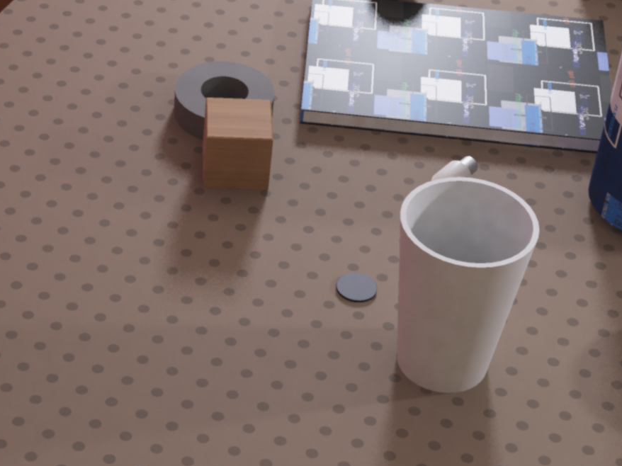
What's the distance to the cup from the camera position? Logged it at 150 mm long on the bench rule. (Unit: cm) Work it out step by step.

Physical span = 15.0 cm, as given
Opposite edges: (465, 389), (470, 177)
Span in pixels = √((470 - 465)² + (389 - 177)²) = 212 px
Focal length ≈ 1790 px
Distance = focal length · physical span / span in pixels = 1790 · 15.0 / 212 = 126.7 cm
